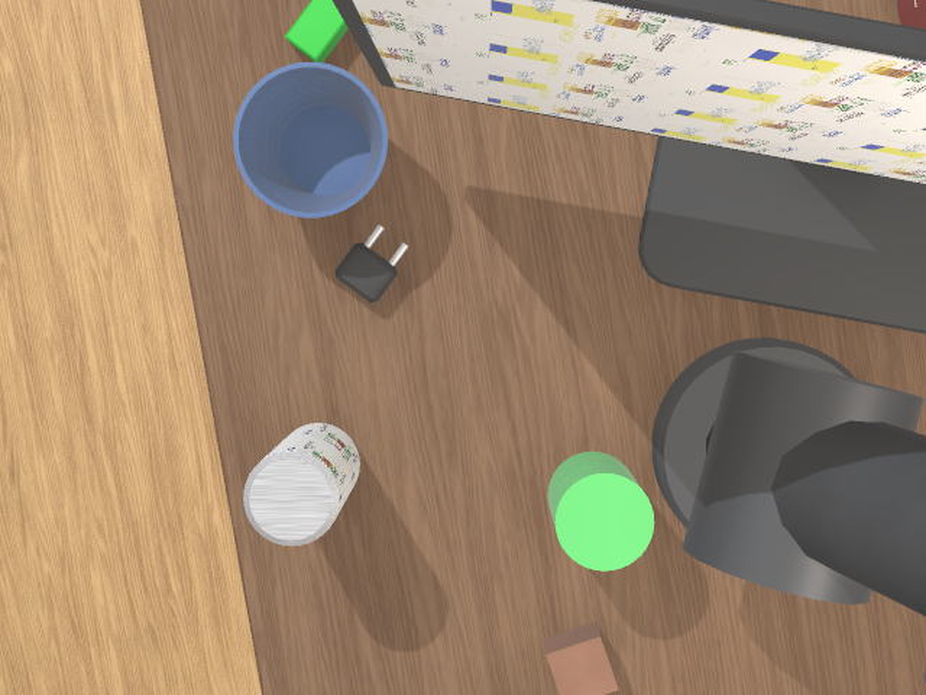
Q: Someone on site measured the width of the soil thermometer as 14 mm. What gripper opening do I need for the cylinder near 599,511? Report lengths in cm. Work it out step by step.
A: Depth ≈ 78.2 cm
Opposite edges: (558, 538), (637, 485)
Span in the image = sqrt((637 - 558)^2 + (538 - 485)^2) = 95 px
Focal length ≈ 1350 px
Physical span = depth * span in the image / focal length = 78.2 * 95 / 1350 = 5.5 cm
